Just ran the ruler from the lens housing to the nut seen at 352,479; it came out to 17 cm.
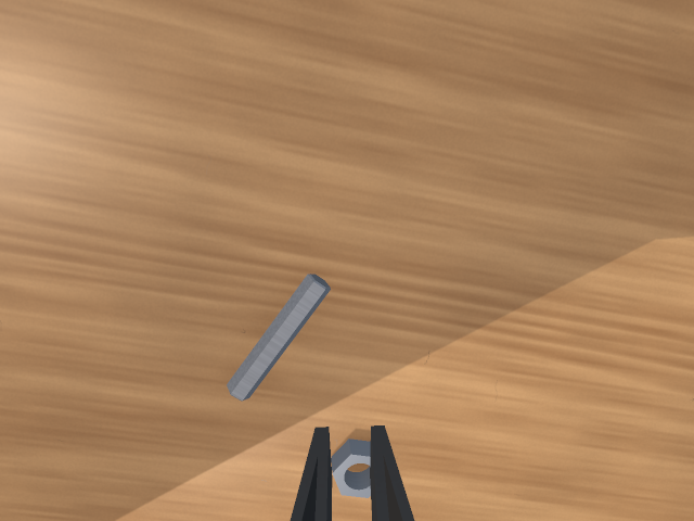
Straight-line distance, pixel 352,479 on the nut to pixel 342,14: 15 cm.
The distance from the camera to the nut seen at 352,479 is 17 cm.
